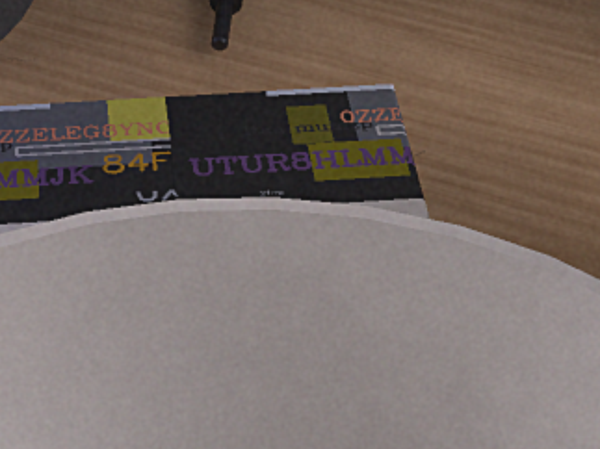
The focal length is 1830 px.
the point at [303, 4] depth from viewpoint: 45 cm.
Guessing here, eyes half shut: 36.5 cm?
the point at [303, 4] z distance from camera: 45 cm.
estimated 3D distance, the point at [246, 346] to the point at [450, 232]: 4.1 cm.
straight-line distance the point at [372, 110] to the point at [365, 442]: 8.8 cm.
